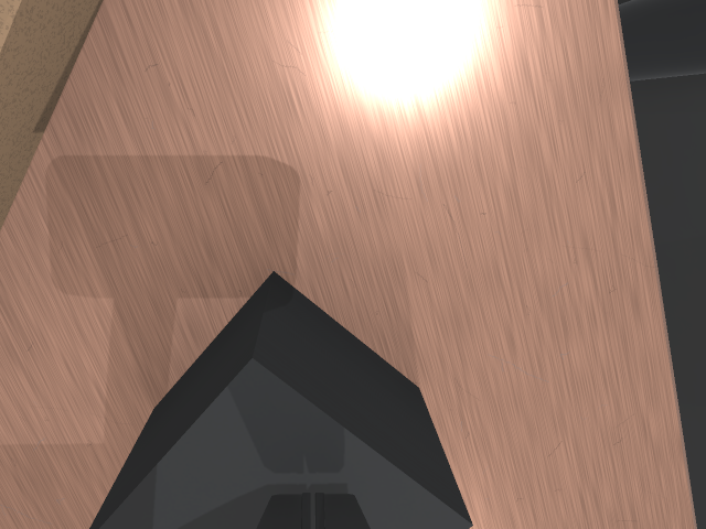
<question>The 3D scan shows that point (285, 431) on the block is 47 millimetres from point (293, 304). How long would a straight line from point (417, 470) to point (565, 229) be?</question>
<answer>87 millimetres</answer>
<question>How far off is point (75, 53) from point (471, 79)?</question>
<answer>106 millimetres</answer>
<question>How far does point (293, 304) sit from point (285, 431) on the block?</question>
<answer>47 millimetres</answer>
